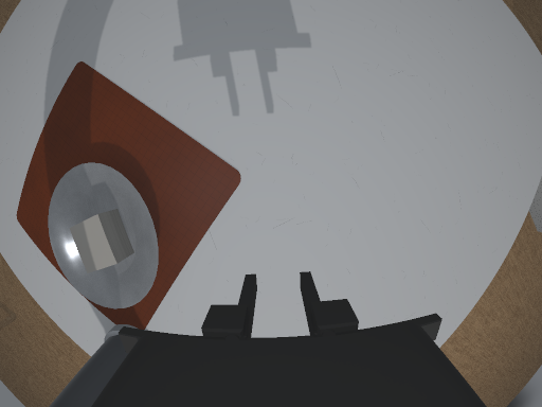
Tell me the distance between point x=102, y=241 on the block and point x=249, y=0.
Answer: approximately 0.316 metres
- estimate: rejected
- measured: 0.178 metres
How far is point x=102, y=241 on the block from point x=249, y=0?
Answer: 0.178 metres
